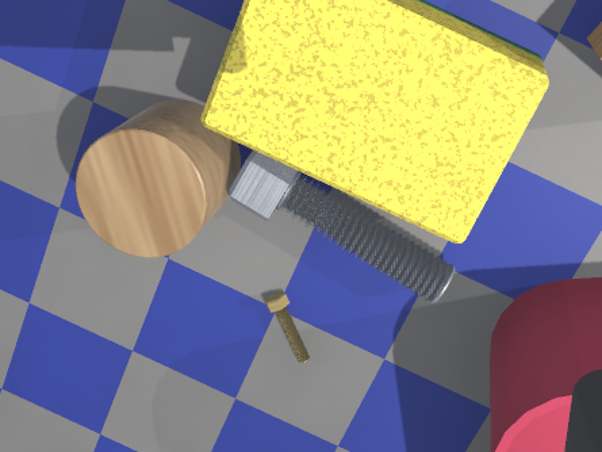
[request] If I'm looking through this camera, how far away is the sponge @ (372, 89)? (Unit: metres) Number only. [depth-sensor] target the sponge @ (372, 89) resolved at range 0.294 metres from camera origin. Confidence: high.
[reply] 0.294
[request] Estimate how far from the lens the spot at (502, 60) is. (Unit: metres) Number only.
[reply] 0.282
